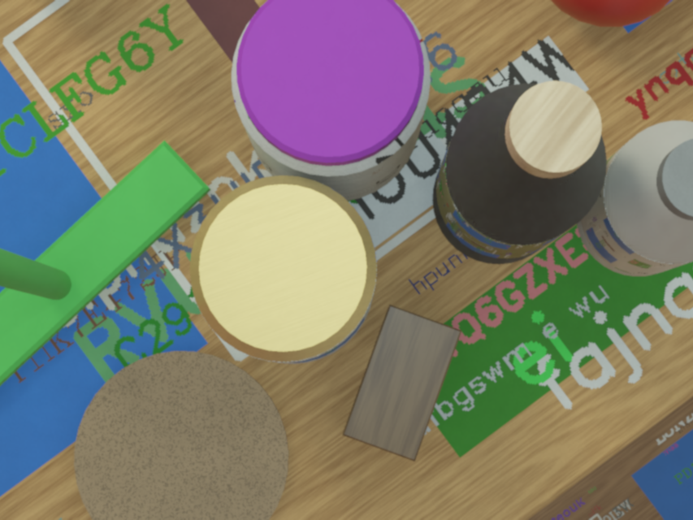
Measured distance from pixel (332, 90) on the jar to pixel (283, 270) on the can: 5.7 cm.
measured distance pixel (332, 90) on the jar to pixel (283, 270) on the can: 5.7 cm
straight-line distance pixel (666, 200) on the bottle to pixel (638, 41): 13.3 cm
